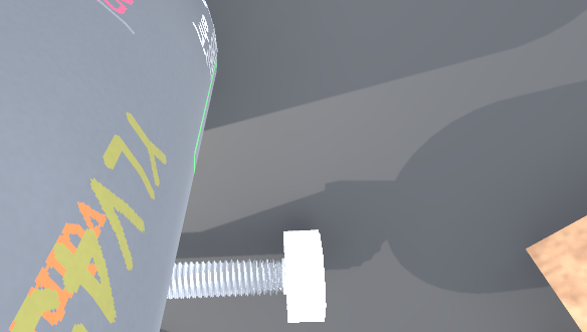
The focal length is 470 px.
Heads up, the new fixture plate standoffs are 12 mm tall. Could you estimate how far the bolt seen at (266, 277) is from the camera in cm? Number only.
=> 14.7
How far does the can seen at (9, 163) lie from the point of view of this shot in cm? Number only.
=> 3.4
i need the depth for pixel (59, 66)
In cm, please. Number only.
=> 4.6
